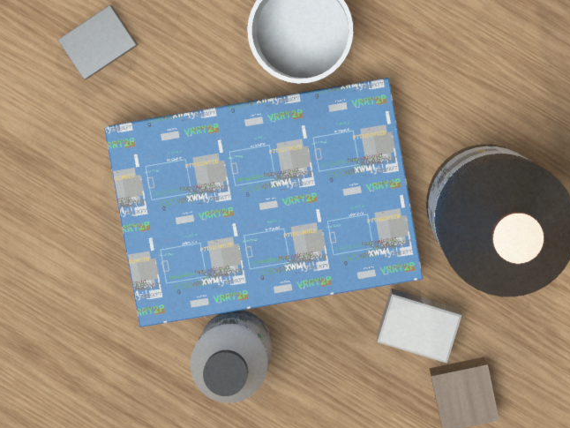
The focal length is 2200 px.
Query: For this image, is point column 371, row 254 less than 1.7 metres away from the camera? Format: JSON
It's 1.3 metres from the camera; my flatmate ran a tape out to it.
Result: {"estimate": true}
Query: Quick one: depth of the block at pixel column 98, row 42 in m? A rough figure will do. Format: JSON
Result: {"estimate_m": 1.3}
